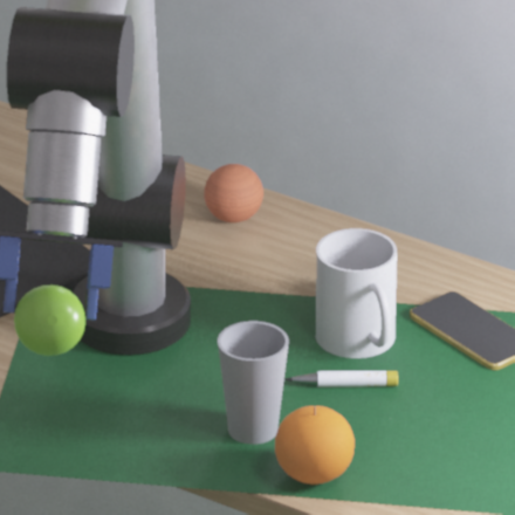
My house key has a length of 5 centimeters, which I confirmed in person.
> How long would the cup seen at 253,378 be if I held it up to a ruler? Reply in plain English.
13 centimeters or so.
